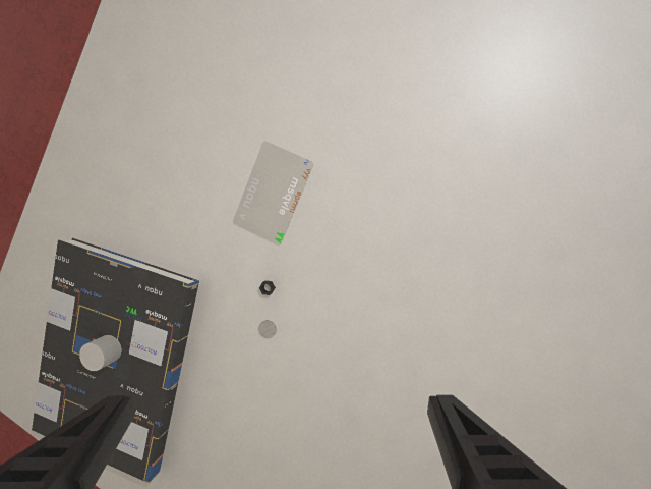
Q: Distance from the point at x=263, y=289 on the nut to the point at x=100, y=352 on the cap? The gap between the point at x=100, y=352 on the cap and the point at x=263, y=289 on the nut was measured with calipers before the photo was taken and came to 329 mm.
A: 329 mm.
